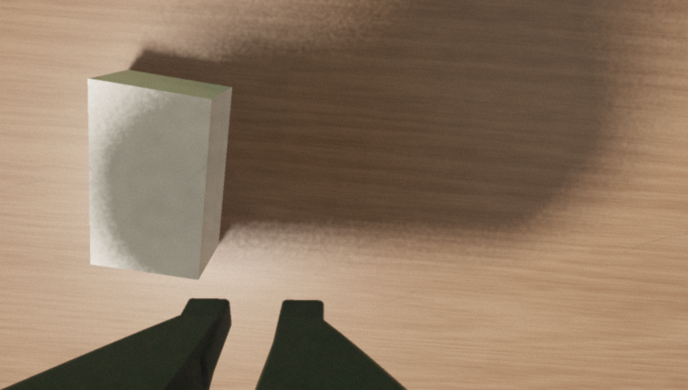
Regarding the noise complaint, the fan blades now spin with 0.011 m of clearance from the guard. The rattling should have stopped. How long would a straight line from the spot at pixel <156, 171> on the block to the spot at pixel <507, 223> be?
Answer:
The distance from the spot at pixel <156, 171> on the block to the spot at pixel <507, 223> is 0.103 m.
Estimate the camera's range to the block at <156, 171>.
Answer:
The camera sees the block at <156, 171> at a depth of 0.121 m.
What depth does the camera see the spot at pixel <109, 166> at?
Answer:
Measured from the camera, the spot at pixel <109, 166> is 0.12 m away.
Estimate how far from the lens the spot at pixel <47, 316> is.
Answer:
The depth of the spot at pixel <47, 316> is 0.162 m.
